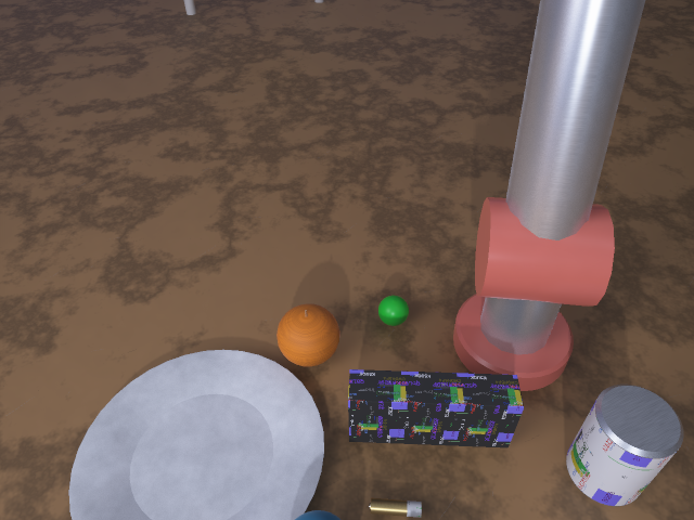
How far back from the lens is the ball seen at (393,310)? 676 mm
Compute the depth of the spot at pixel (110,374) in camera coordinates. 657 mm
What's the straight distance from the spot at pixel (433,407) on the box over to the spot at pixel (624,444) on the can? 169 mm
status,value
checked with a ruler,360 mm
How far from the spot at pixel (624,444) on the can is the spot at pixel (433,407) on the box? 360 mm
